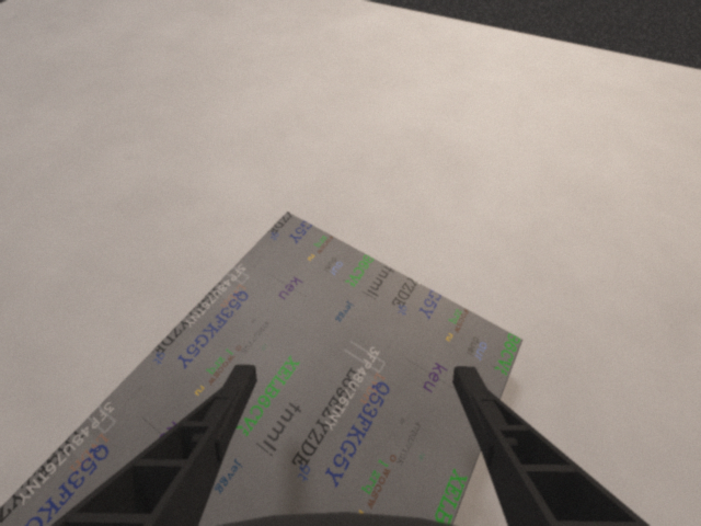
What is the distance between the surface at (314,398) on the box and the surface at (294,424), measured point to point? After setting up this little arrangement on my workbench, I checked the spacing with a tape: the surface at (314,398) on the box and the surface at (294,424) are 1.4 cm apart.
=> 1.4 cm
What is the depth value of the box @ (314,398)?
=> roughly 15.5 cm
